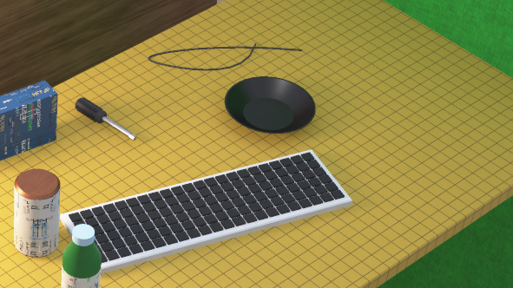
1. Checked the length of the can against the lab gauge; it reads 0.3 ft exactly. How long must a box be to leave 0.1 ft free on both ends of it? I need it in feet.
0.5 ft
